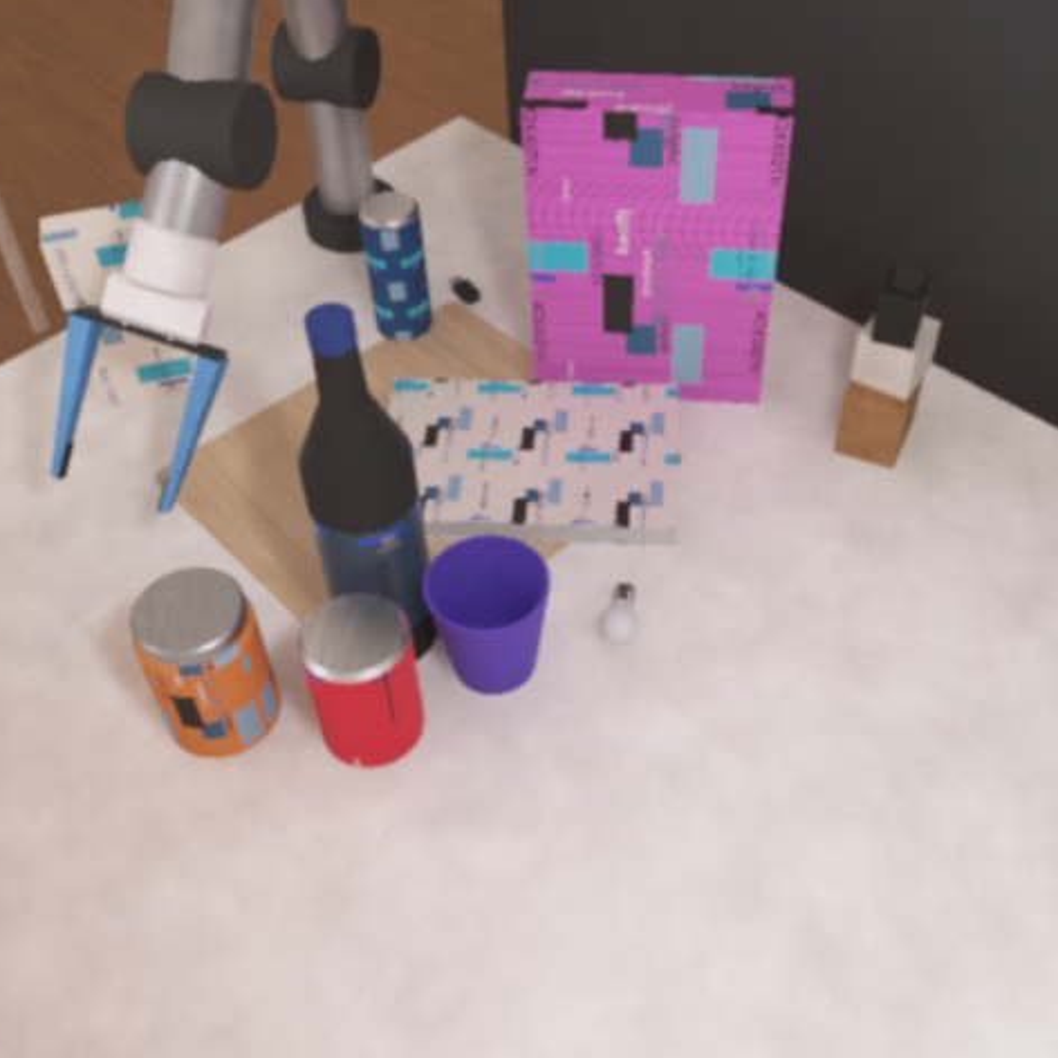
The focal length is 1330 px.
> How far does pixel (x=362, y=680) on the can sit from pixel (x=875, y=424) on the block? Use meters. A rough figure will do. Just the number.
0.48
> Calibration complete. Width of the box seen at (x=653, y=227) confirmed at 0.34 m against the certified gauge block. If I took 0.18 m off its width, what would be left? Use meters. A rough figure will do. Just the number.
0.16
